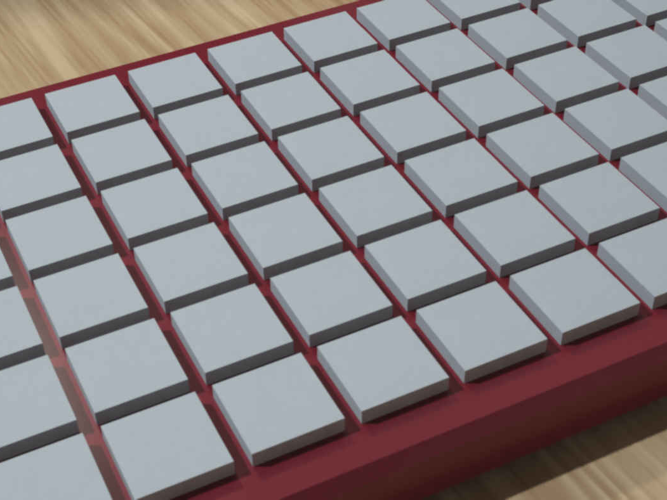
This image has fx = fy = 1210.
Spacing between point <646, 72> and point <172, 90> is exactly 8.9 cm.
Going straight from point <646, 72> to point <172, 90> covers 8.9 cm.
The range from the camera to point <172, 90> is 22.7 cm.
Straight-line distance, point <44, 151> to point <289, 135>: 4.3 cm.
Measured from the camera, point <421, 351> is 17.5 cm away.
